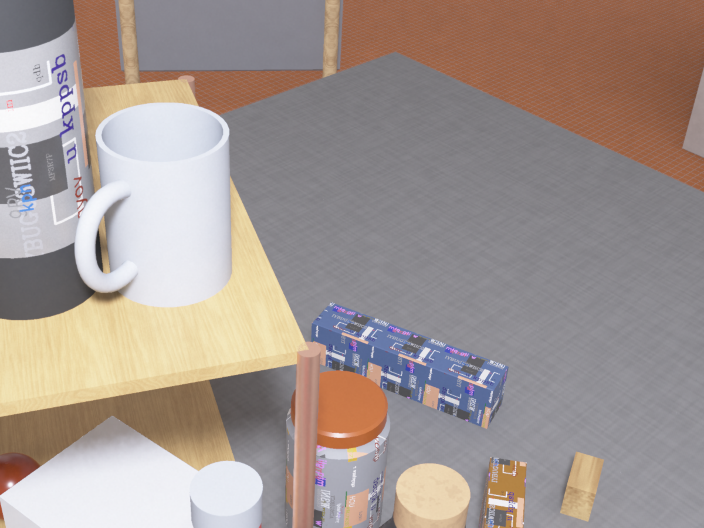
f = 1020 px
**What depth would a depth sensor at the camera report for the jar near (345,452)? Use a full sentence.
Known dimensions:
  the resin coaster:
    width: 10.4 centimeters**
The depth of the jar near (345,452) is 70.7 centimeters.

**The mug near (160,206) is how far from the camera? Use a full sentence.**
Along the camera's viewing axis, the mug near (160,206) is 51.7 centimeters out.

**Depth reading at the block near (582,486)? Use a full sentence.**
The scene depth at the block near (582,486) is 79.5 centimeters.

